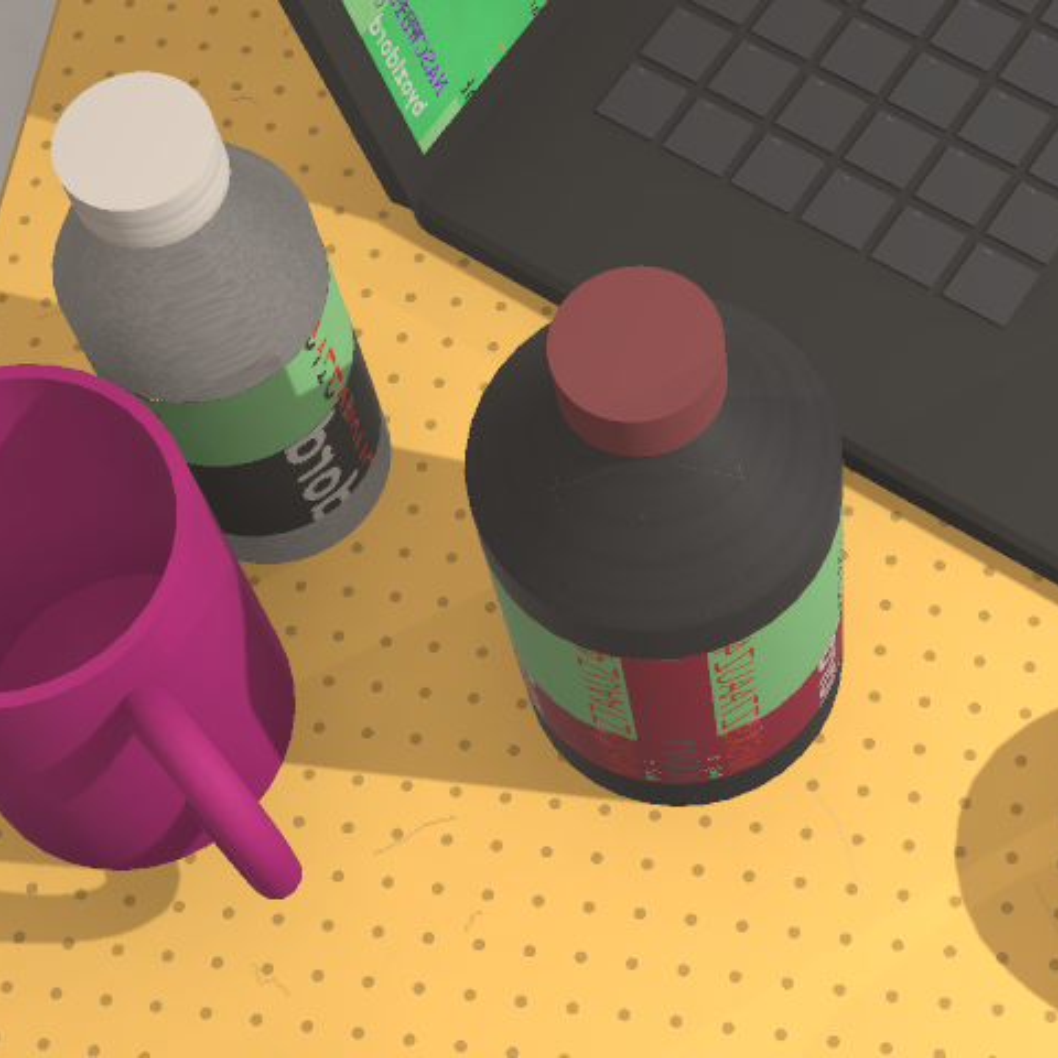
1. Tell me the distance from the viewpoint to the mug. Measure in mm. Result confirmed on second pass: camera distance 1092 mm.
1092
